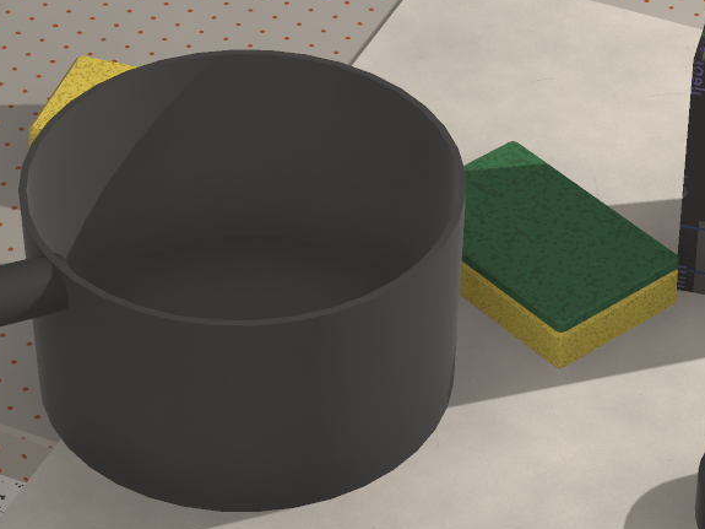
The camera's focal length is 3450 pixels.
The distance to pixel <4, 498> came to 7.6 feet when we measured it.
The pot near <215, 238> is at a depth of 4.4 feet.
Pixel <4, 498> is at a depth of 7.6 feet.
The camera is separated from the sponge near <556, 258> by 4.3 feet.
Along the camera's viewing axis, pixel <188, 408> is 3.9 feet out.
